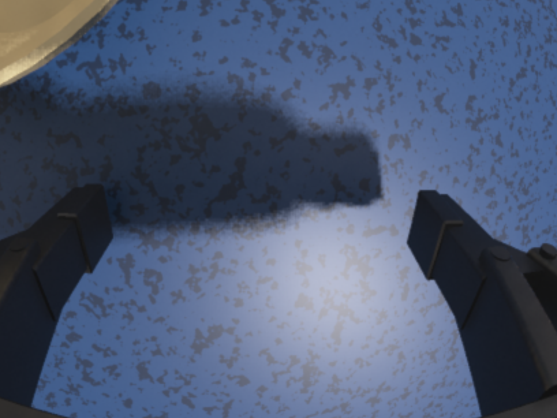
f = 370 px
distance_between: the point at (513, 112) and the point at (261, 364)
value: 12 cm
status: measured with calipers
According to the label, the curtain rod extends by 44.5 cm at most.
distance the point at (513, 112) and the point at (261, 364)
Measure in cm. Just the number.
12
